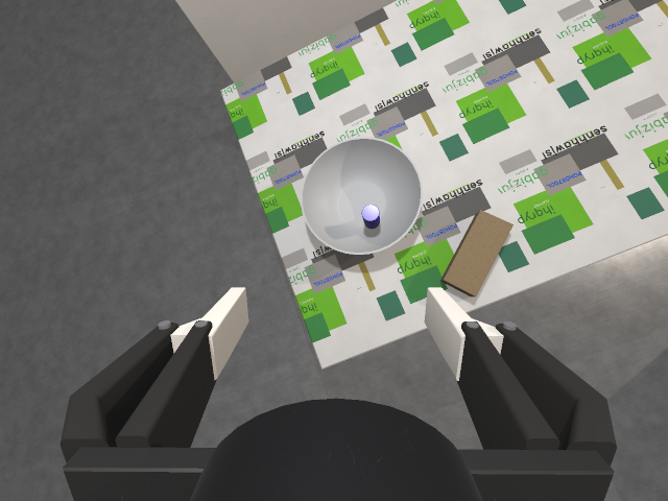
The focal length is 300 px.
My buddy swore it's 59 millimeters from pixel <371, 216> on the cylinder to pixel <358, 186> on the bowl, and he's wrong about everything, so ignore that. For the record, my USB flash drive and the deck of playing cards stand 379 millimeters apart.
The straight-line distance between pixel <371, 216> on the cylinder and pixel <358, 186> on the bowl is 86 millimeters.
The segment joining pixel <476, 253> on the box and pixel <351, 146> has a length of 242 millimeters.
